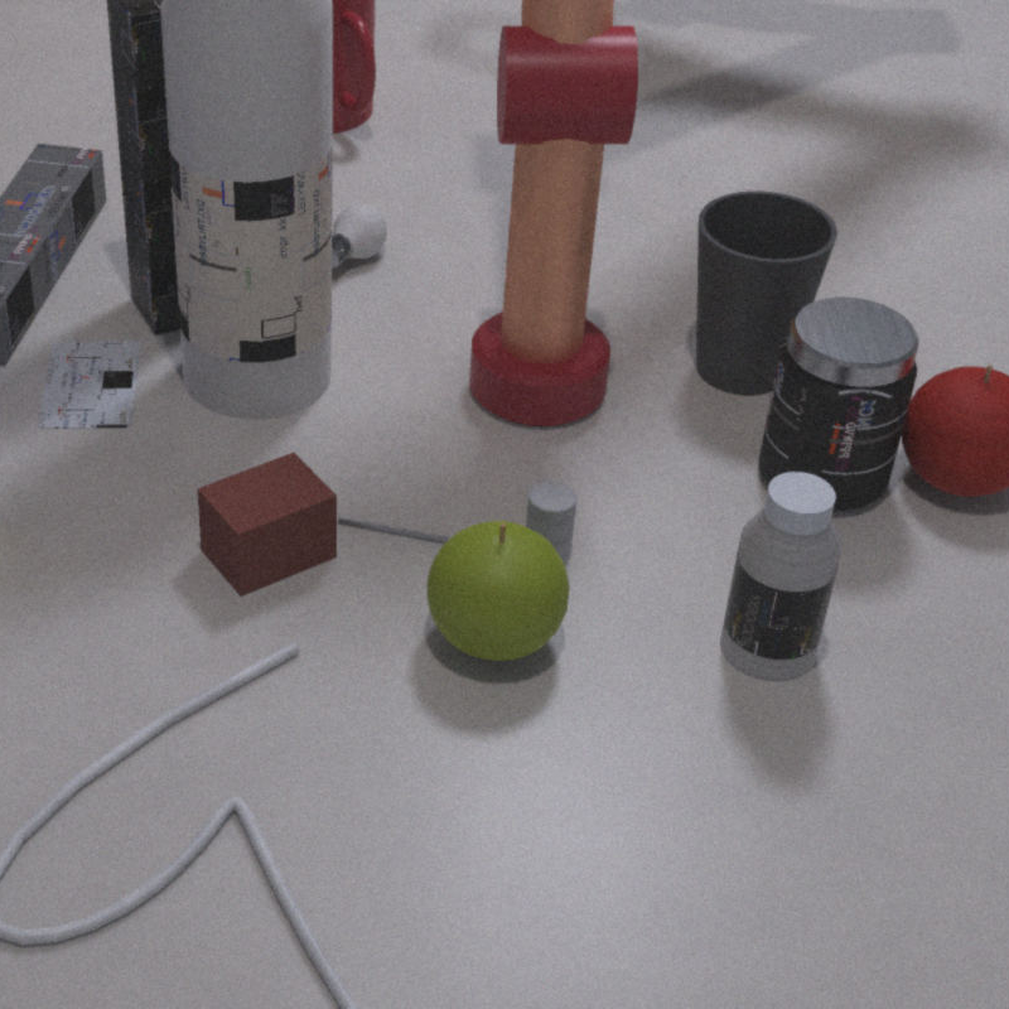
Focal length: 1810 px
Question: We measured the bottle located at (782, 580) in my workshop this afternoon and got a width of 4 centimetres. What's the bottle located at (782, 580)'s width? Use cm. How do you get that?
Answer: Actual span = 4.0 cm, as given
So the width is 4.0 cm.
